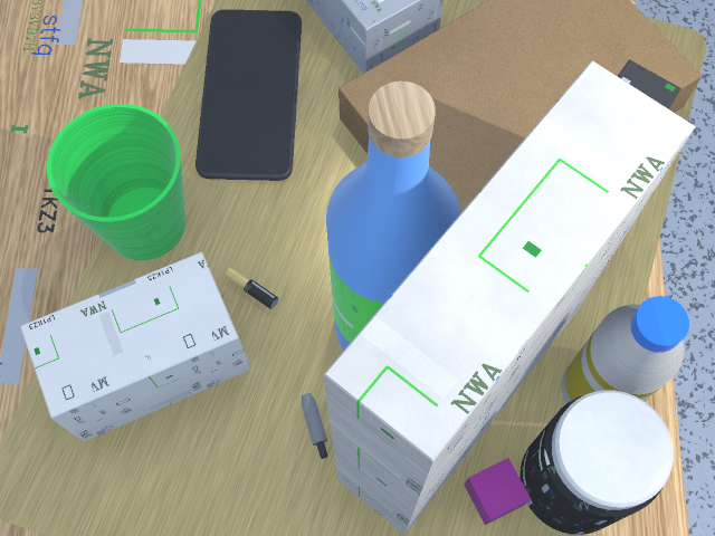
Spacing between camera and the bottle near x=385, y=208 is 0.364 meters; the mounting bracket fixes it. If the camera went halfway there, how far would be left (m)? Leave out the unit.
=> 0.182
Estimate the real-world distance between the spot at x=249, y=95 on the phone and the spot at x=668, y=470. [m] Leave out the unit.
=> 0.328
